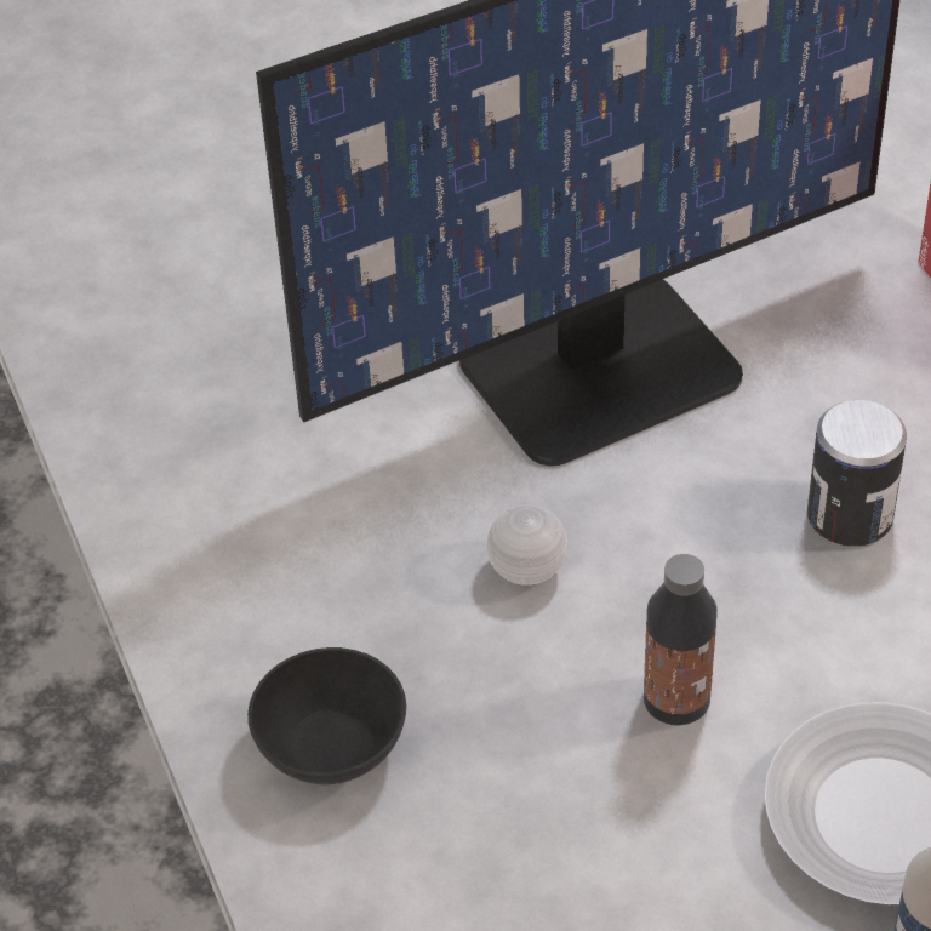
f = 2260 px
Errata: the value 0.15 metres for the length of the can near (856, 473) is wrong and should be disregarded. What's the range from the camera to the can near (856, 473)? 1.84 metres, roughly.
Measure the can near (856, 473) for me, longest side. I make the can near (856, 473) about 0.13 metres.
